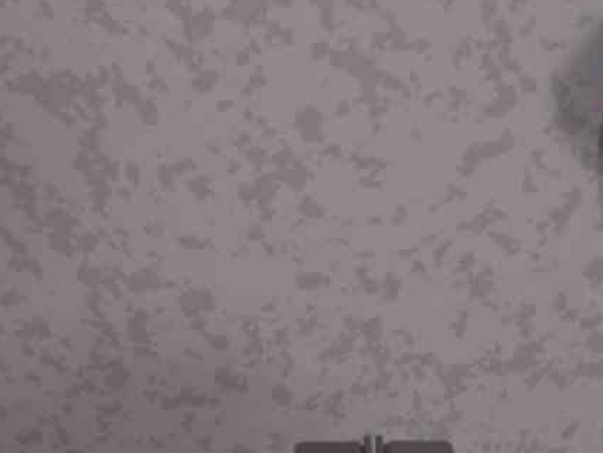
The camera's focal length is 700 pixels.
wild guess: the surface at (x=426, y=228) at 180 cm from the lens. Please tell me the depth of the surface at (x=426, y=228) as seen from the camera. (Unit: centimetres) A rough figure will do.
20
